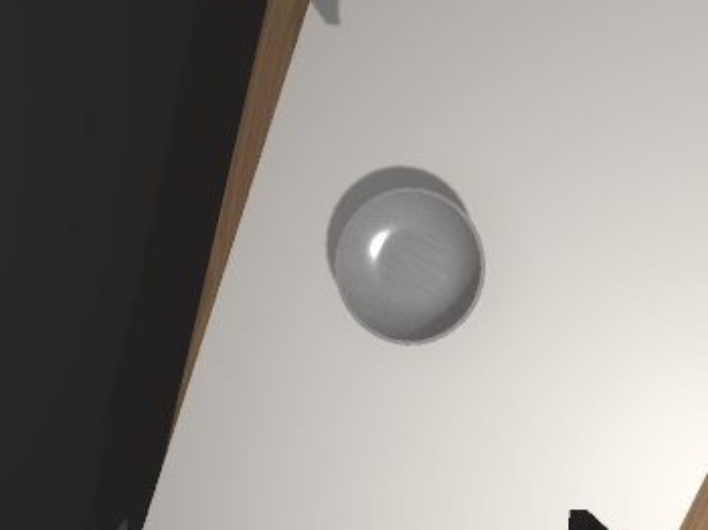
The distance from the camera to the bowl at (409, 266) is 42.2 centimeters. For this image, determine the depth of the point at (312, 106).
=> 45.3 centimeters
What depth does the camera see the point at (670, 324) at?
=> 36.1 centimeters
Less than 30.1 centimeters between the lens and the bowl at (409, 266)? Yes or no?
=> No
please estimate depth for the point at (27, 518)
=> 86.3 centimeters
